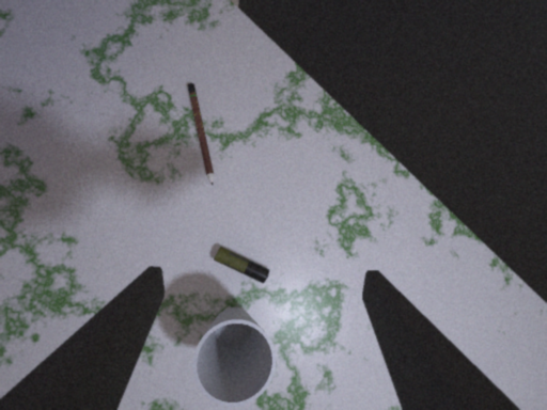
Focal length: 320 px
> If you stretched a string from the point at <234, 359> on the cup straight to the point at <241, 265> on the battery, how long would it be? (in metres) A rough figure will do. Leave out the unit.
0.1
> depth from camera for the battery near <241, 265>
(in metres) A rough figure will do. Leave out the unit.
0.36
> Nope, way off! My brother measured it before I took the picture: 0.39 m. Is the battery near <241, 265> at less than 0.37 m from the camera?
no
